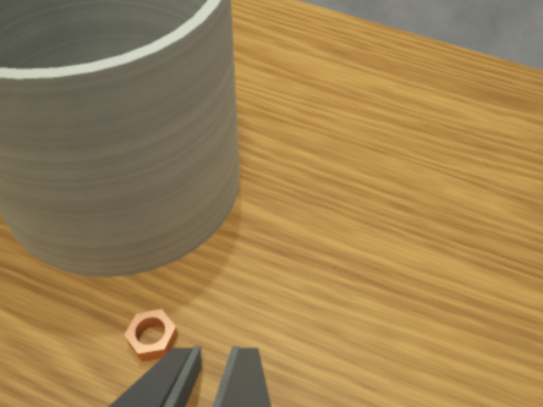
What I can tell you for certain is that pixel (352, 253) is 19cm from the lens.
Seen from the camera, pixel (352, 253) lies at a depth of 19cm.
